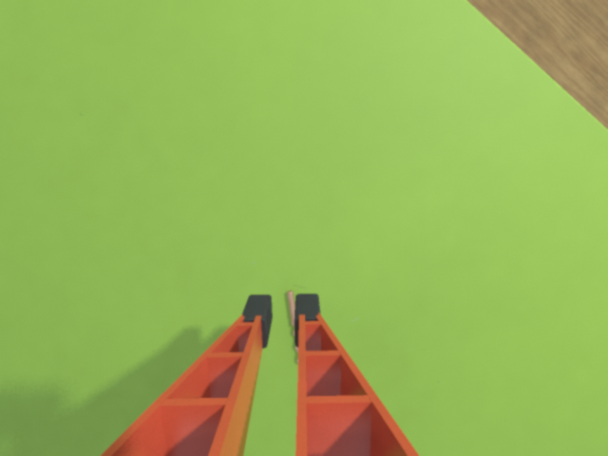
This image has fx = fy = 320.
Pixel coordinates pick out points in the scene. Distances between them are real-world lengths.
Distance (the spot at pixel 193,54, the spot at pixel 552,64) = 44.5 inches
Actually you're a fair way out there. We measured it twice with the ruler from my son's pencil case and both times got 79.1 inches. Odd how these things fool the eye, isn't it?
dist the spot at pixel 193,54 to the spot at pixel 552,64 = 79.1 inches
